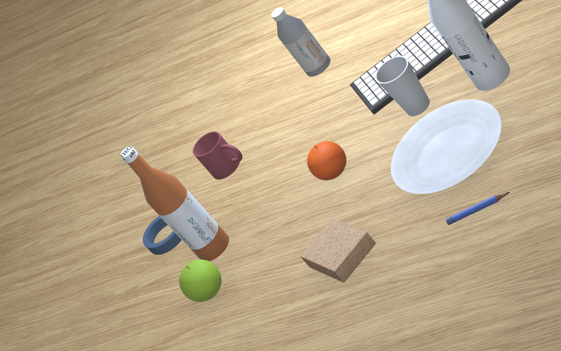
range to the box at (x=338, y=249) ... 2.7 m
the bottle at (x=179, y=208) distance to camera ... 2.9 m
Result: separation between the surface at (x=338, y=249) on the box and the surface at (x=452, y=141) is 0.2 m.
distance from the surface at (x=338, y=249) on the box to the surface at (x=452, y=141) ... 0.2 m
